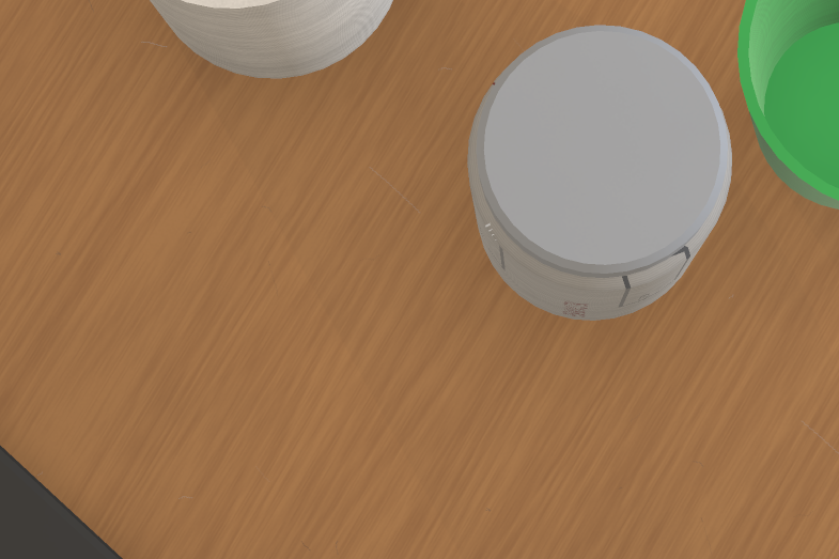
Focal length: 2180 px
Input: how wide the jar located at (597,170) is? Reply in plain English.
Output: roughly 6.9cm
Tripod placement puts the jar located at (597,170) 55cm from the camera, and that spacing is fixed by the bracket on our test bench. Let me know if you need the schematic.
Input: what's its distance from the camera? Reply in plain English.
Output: The depth is 55cm.
